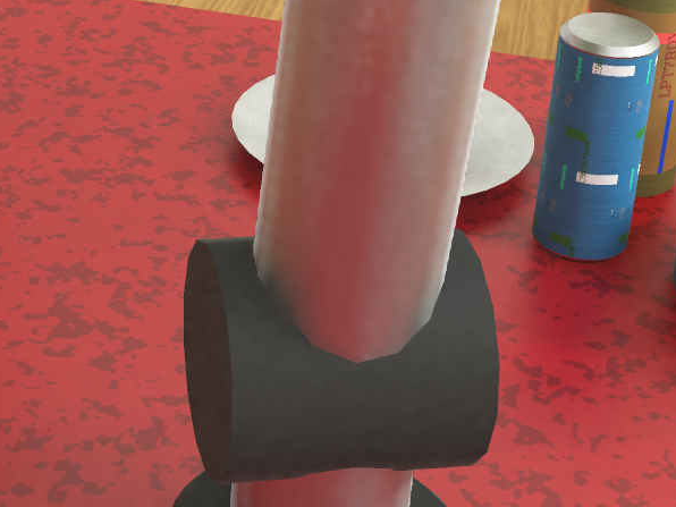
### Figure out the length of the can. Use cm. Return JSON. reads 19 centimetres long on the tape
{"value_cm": 19}

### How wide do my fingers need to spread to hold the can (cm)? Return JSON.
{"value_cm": 7}

